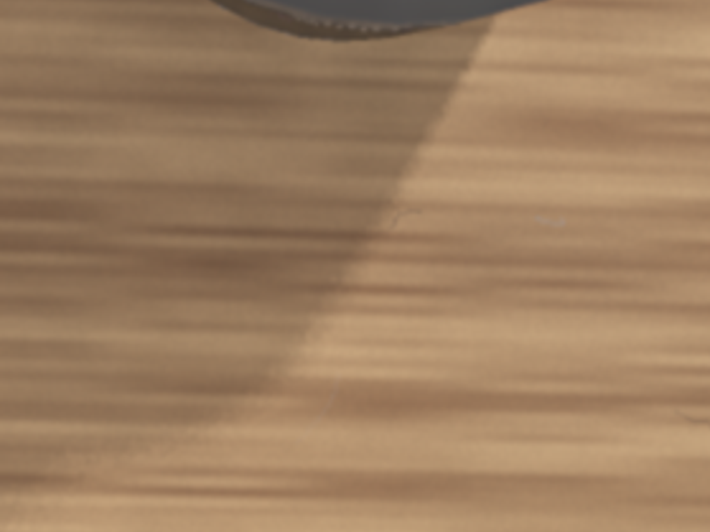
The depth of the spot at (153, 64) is 8.2 inches.
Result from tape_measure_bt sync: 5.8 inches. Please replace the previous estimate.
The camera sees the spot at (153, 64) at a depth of 5.8 inches.
